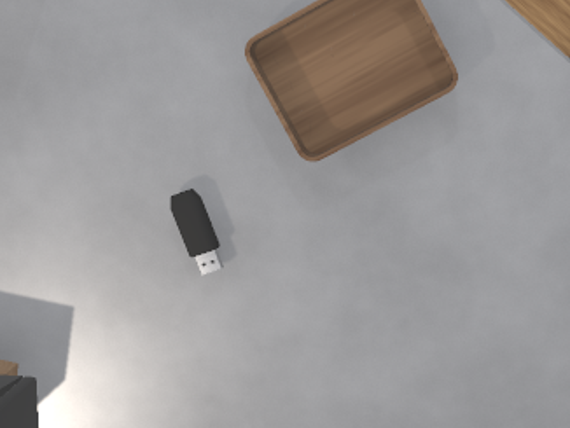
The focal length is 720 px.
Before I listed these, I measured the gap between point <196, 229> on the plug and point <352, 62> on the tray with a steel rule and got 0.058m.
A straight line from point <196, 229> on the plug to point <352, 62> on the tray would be 0.058m long.
